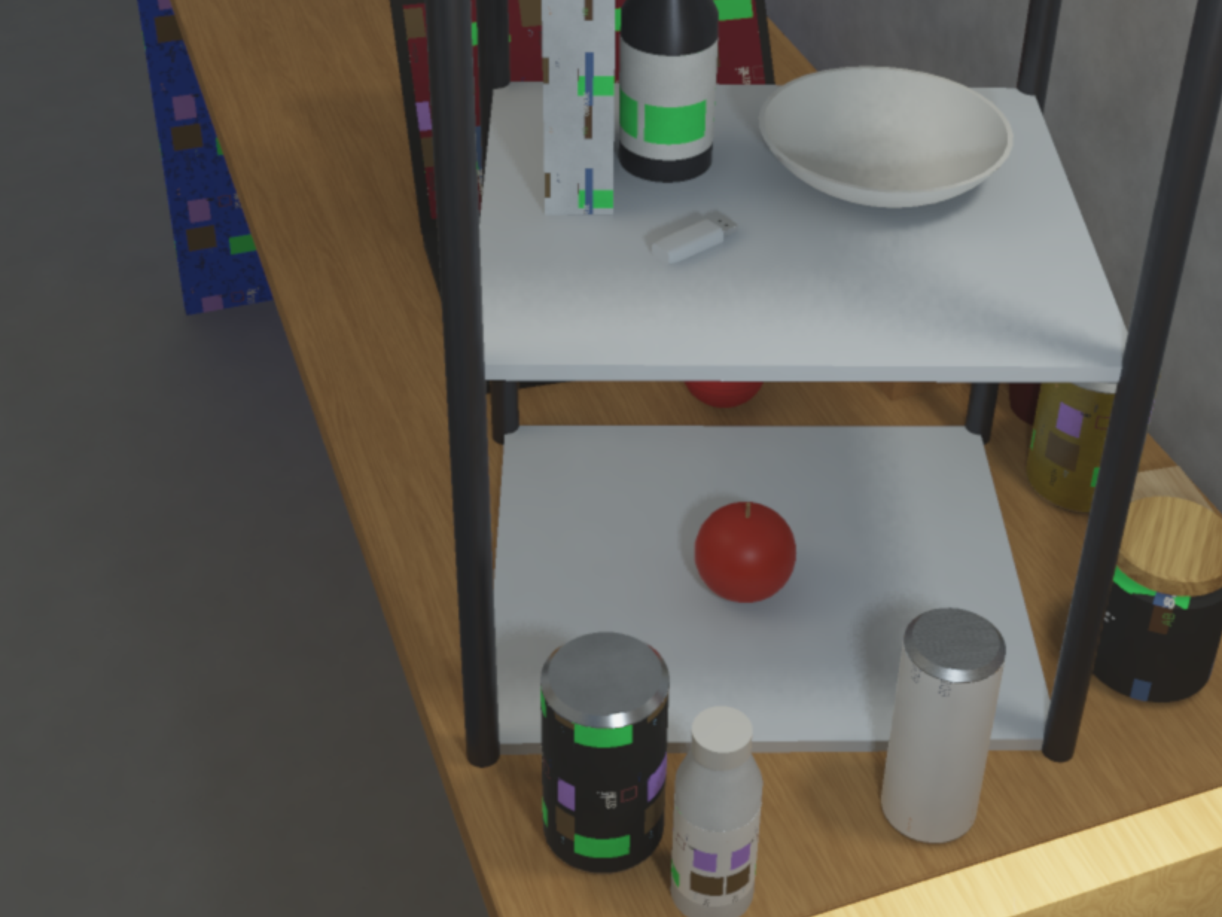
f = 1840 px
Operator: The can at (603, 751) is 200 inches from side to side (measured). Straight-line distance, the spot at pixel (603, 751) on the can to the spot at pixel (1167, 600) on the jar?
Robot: They're about 13.5 inches apart.
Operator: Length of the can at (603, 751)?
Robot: Roughly 5.2 inches.
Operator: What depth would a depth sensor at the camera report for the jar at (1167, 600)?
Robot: 41.3 inches.
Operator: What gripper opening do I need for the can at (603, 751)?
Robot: About 2.5 inches, going by the photo. Is 200 inches a typo?
